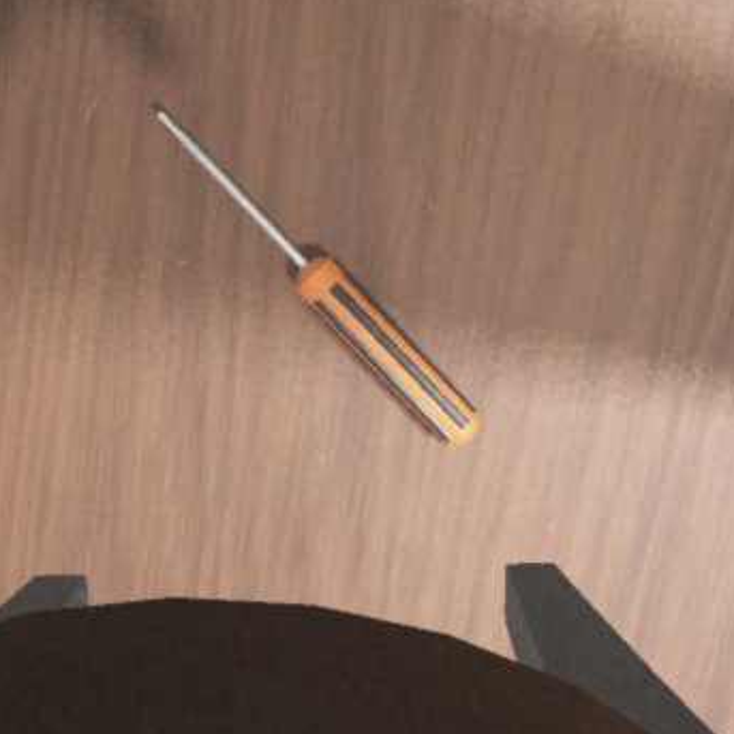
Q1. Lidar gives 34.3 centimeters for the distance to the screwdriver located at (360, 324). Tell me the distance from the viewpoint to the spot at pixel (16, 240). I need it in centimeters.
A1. 35.3 centimeters

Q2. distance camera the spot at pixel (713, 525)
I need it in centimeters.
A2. 37.4 centimeters

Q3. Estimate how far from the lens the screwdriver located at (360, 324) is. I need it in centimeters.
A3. 34.3 centimeters

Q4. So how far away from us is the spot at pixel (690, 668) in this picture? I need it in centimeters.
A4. 38.7 centimeters

